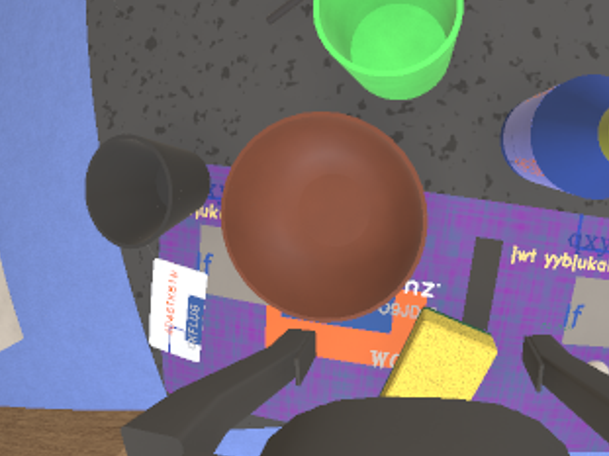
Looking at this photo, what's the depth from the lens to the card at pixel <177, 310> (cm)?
Looks like 40.6 centimetres.
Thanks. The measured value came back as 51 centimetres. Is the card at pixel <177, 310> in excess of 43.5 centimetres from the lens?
Yep.
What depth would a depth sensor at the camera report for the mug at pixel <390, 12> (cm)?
That's 39.9 centimetres.
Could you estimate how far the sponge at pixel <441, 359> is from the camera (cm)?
That's 40.2 centimetres.
